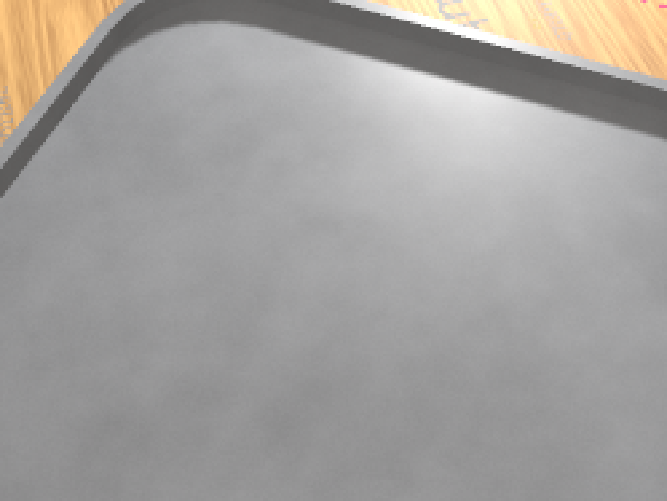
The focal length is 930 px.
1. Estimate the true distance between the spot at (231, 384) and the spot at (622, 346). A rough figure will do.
0.12 meters.
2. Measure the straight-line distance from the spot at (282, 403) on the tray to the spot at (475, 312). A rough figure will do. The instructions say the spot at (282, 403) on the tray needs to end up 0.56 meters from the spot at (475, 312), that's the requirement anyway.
0.07 meters.
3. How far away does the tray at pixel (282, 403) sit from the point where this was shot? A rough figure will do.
0.28 meters.
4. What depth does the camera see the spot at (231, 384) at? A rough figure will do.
0.28 meters.
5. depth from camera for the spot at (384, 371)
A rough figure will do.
0.28 meters.
